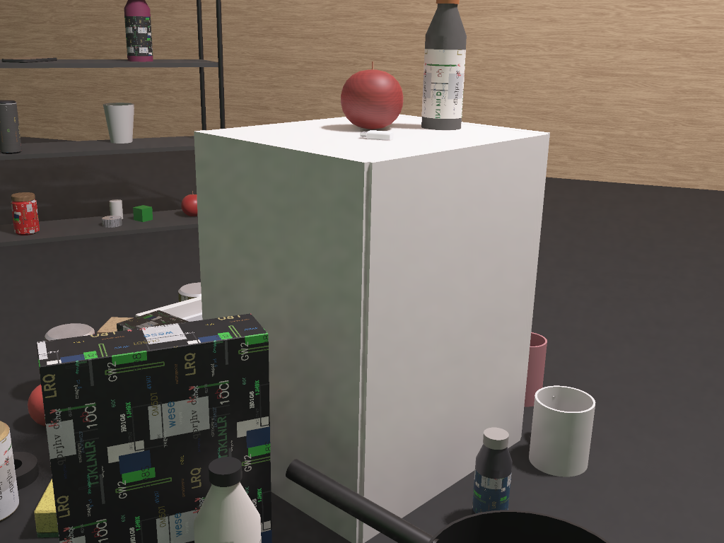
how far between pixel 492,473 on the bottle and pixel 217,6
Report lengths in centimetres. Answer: 164.1
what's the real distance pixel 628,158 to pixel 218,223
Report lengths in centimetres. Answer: 244.7
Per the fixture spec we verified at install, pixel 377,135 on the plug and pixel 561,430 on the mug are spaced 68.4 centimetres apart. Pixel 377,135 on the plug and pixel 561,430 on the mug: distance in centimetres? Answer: 68.4
